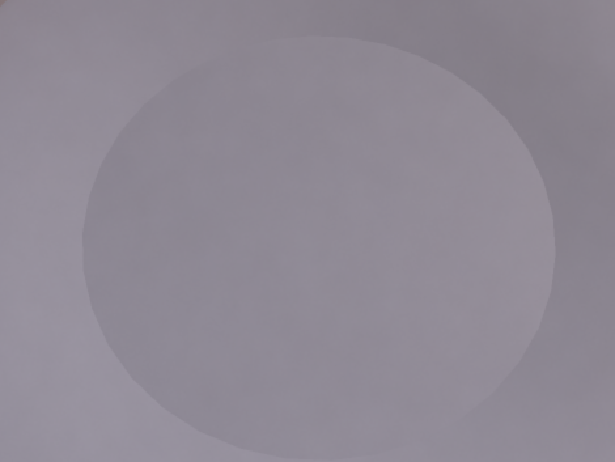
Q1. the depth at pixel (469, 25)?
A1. It's 340 mm away.

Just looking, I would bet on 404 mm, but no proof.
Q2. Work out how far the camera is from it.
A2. 340 mm, roughly.

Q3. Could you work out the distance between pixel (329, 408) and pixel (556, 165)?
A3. My estimate is 108 mm.

